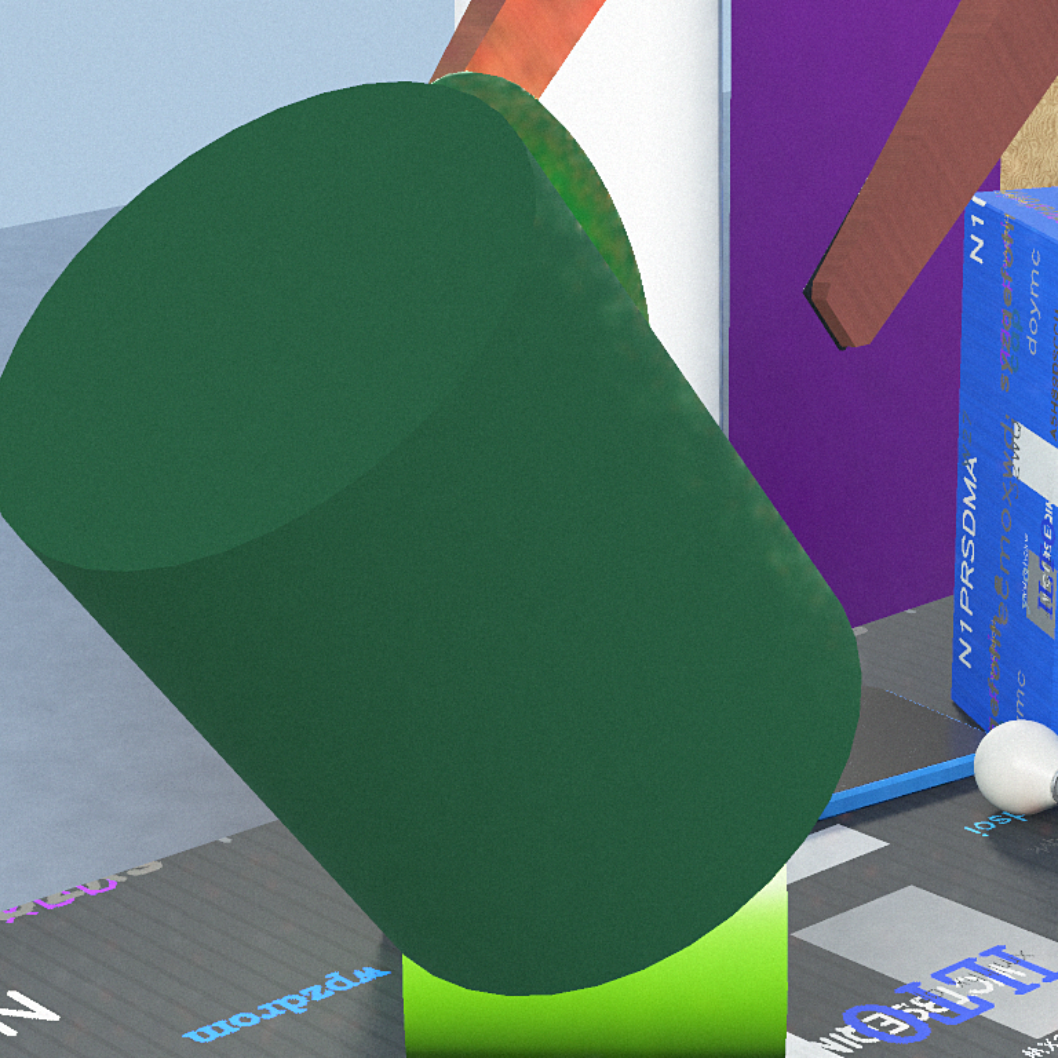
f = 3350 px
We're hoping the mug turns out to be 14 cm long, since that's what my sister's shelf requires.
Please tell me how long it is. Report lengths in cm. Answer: Roughly 11.2 centimeters.
